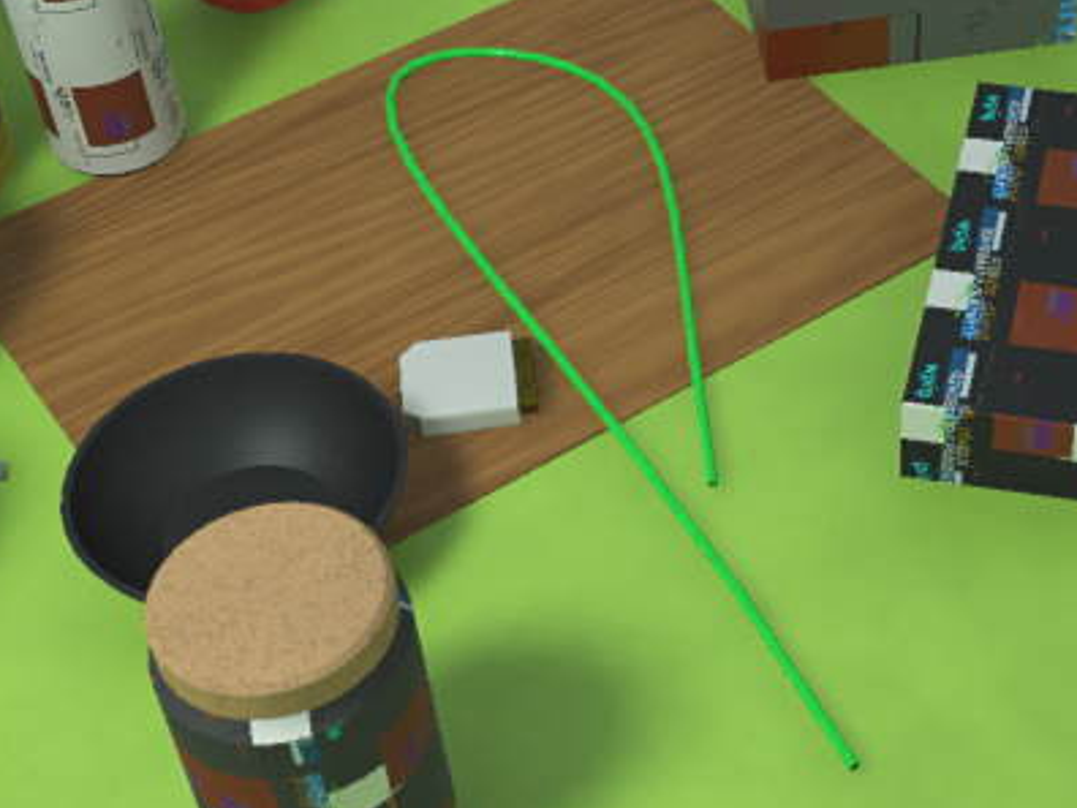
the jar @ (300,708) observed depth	620 millimeters
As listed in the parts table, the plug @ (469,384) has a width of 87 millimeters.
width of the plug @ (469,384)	87 millimeters
